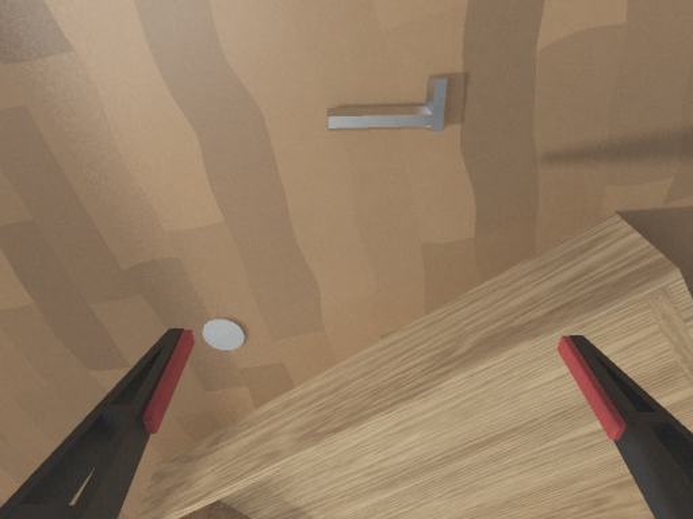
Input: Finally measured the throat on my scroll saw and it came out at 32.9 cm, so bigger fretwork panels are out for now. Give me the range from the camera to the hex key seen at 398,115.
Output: 16.4 cm
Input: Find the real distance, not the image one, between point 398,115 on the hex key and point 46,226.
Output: 16.4 cm
